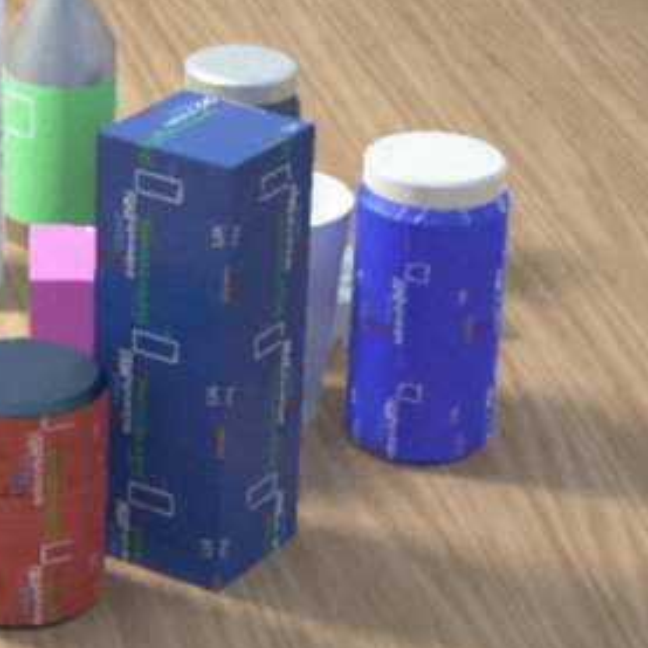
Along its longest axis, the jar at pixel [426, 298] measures 0.16 m.
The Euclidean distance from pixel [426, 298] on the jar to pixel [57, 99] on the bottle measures 0.31 m.
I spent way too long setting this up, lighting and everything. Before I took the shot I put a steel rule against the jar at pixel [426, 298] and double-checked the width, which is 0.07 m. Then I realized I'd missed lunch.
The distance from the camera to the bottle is 1.61 m.
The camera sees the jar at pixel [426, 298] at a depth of 1.4 m.
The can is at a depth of 1.25 m.
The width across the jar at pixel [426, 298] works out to 0.07 m.
